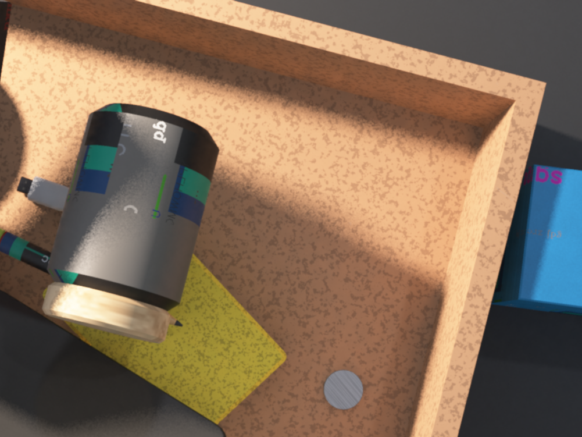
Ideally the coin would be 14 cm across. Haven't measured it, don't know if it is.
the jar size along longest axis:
10.1 cm.
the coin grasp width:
2.1 cm.
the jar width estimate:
6.2 cm.
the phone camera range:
55 cm.
